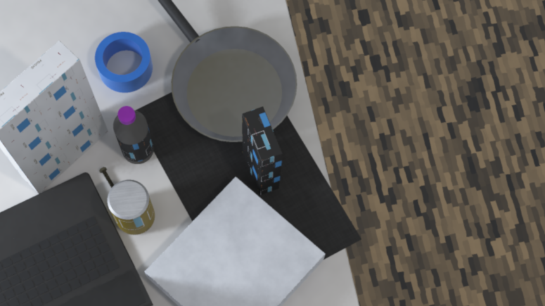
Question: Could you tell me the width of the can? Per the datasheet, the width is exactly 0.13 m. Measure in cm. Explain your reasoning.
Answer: Actual size ≈ 13.0 cm (as stated)
Answer: 13.0 cm
